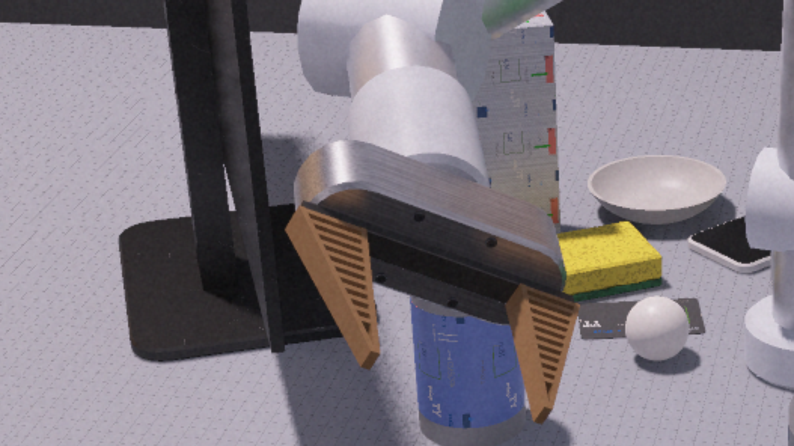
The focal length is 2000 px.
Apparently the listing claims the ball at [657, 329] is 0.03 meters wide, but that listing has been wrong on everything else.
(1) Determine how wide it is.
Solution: ~0.04 meters.
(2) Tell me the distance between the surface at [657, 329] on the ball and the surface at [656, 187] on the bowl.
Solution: ~0.29 meters.
